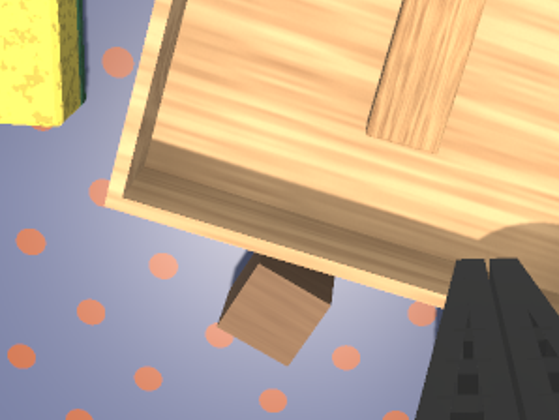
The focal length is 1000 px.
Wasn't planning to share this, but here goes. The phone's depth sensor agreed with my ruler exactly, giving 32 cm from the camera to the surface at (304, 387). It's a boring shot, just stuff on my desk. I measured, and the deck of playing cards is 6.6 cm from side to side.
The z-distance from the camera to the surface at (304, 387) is 32 cm.
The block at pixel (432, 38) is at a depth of 25.9 cm.
